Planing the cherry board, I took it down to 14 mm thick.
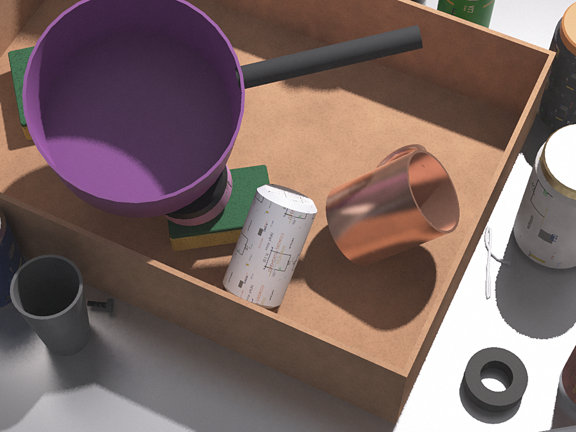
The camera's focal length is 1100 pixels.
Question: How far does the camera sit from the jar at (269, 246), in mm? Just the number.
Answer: 1050

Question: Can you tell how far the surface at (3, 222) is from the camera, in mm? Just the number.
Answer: 1054

